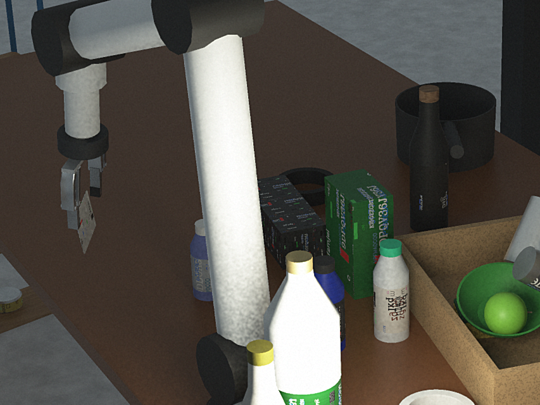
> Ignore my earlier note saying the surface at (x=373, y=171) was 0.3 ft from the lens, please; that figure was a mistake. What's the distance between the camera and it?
9.4 ft
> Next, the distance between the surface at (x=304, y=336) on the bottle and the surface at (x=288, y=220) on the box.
2.1 ft
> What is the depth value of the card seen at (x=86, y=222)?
8 ft
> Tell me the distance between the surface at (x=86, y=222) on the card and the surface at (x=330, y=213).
1.2 ft
